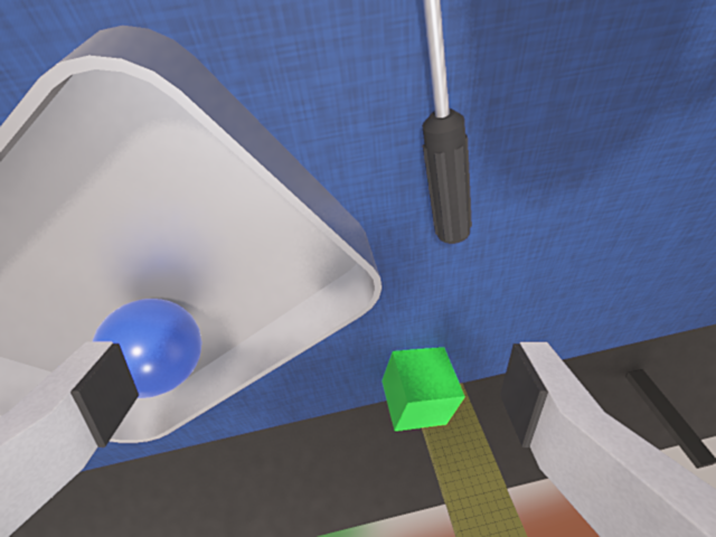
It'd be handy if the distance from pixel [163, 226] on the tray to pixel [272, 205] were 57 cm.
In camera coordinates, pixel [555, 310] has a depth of 24 cm.
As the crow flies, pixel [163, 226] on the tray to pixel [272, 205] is 4 cm.
